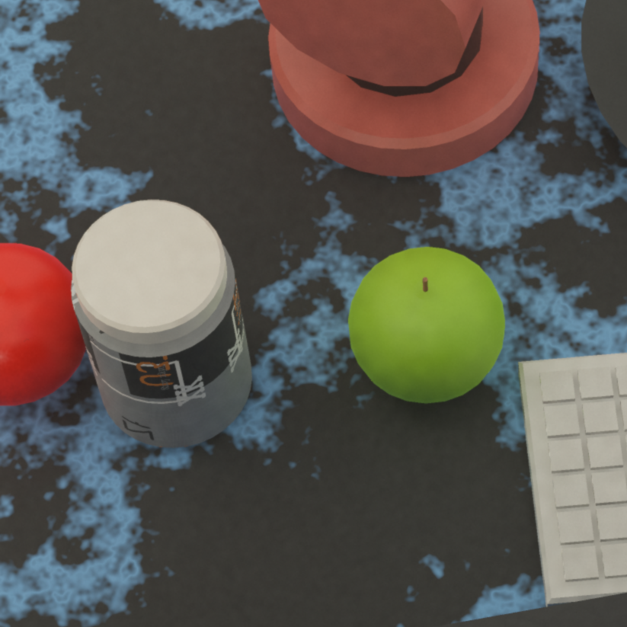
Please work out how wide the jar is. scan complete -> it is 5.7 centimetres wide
5.7 centimetres
